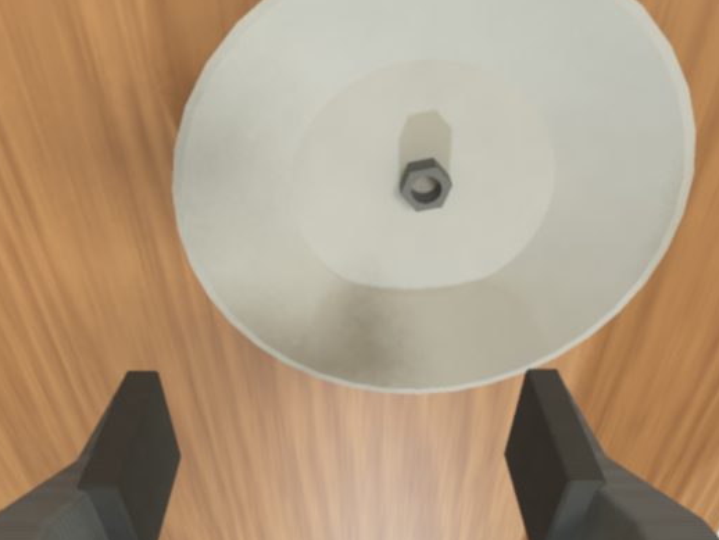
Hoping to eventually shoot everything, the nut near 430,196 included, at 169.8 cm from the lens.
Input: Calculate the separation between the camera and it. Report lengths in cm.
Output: 20.1 cm
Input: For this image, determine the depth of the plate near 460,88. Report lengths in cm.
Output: 18.3 cm
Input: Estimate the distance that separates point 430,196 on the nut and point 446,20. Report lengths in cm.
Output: 6 cm
